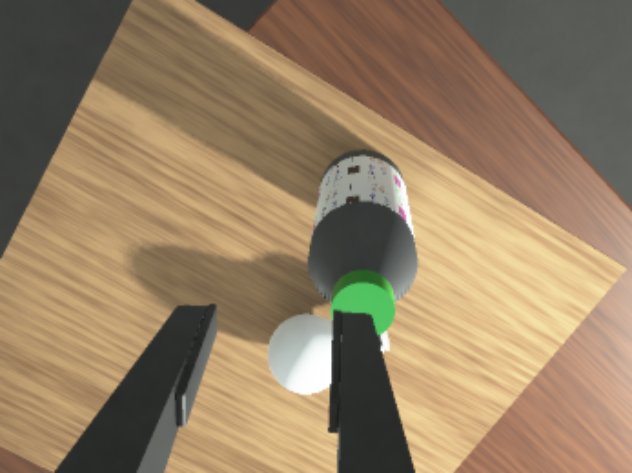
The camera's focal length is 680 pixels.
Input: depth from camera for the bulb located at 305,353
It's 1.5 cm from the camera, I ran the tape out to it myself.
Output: I think there's been a mix-up: it looks like 46.8 cm, not 1.5 cm.
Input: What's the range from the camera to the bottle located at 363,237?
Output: 34.4 cm
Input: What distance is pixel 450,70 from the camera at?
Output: 43.5 cm
